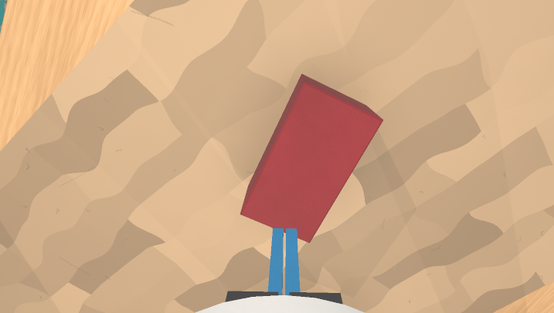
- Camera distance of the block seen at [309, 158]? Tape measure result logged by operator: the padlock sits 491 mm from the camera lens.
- Approx. 161 mm
